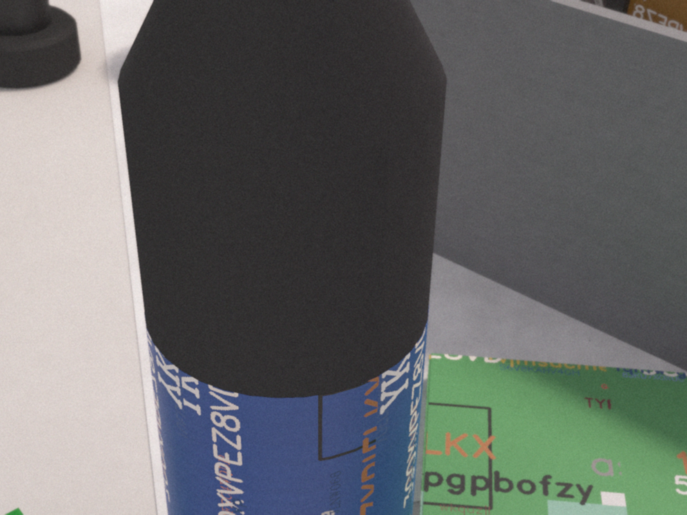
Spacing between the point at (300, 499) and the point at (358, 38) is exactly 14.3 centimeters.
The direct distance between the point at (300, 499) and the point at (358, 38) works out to 14.3 centimeters.
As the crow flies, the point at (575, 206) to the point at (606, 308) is 5.8 centimeters.
